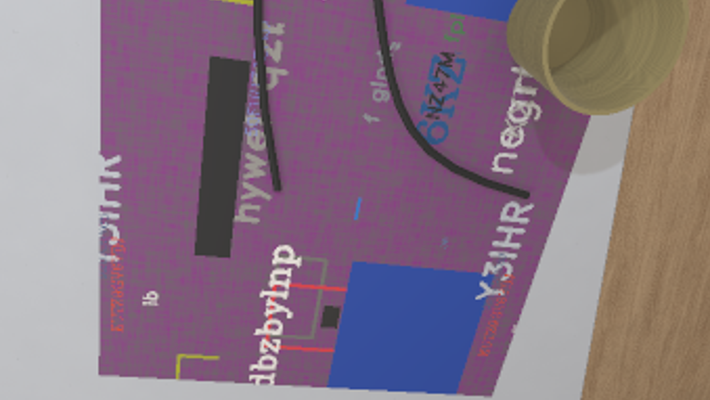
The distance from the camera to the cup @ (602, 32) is 16.5 inches.
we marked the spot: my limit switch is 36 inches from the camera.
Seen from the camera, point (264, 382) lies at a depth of 19.2 inches.
